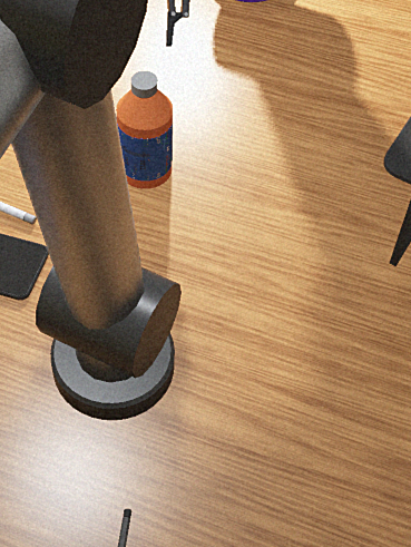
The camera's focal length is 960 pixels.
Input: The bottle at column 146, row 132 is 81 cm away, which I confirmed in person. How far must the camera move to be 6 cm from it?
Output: It works out to 75 cm.
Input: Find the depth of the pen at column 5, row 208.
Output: The distance from the camera to the pen at column 5, row 208 is 84.5 cm.
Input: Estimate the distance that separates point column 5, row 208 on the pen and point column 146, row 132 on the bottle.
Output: The Euclidean distance from point column 5, row 208 on the pen to point column 146, row 132 on the bottle measures 14.7 cm.
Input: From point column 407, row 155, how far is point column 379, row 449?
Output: The distance from point column 407, row 155 to point column 379, row 449 is 29.5 cm.
